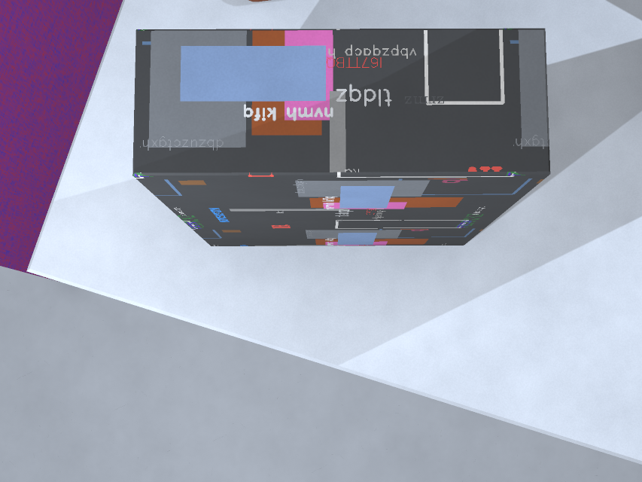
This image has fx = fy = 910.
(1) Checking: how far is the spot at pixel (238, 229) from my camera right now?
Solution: 0.46 m.
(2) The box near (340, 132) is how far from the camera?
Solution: 0.322 m.
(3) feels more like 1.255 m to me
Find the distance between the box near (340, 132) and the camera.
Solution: 0.322 m.
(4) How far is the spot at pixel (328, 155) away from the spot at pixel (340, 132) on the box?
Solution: 0.01 m.
